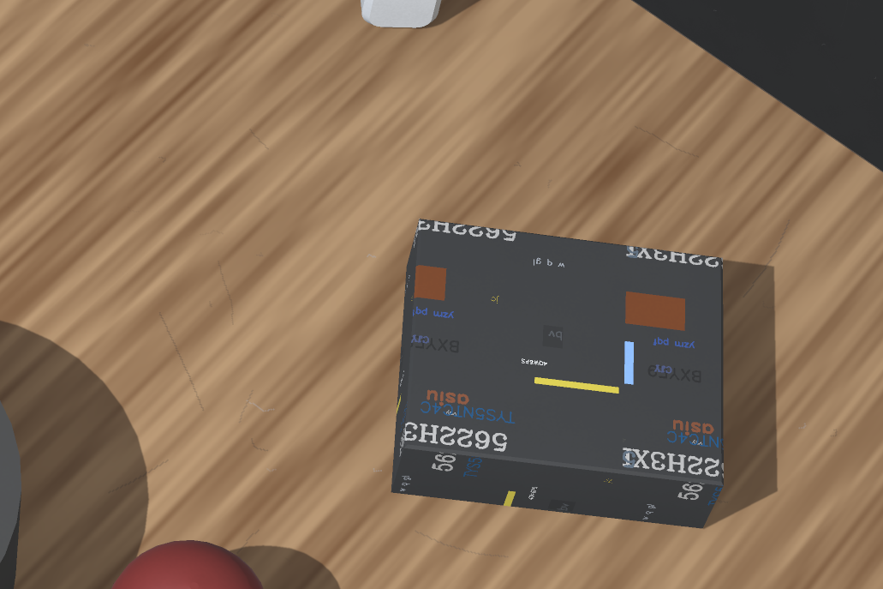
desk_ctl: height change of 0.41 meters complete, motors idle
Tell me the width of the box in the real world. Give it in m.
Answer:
0.09
